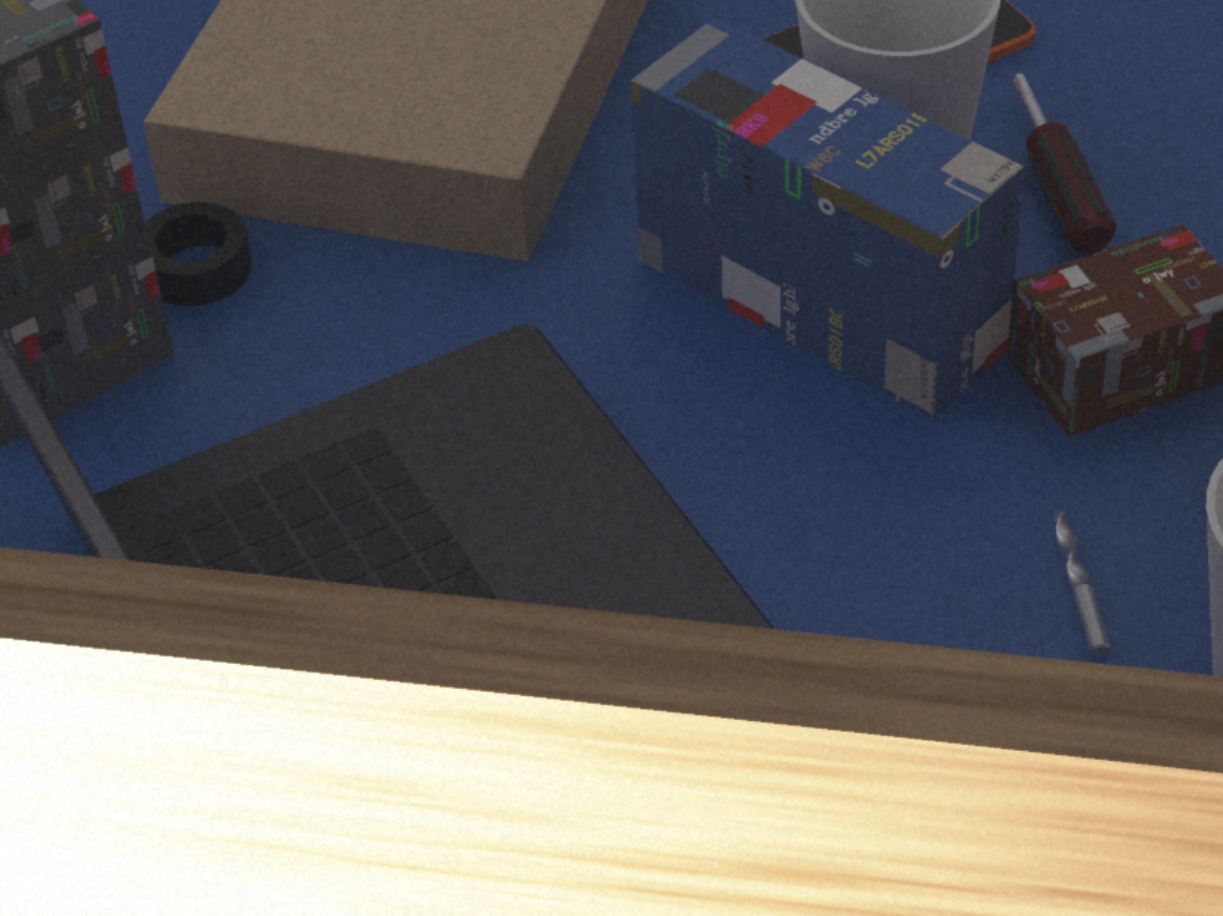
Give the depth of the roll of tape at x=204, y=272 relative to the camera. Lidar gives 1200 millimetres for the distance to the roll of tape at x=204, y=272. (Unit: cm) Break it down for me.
Distance = 120.0 cm (from the question)
Answer: 120.0 cm
